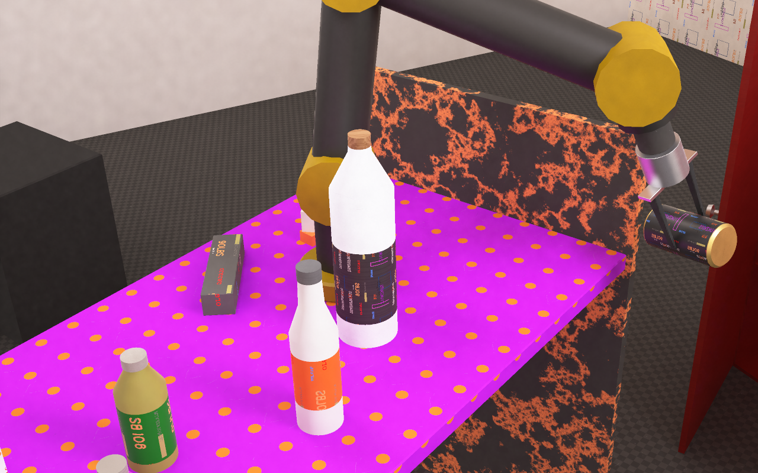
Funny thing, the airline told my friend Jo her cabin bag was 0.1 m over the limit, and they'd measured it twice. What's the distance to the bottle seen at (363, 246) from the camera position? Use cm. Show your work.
Actual span ≈ 8.6 cm
Edge pixels: (332, 239), (395, 237)
Span in pixels = √((395 - 332)² + (239 - 237)²) = 63 px
Focal length ≈ 940 px
Distance = focal length · actual span / span in pixels = 940 · 8.6 / 63 = 128.3 cm
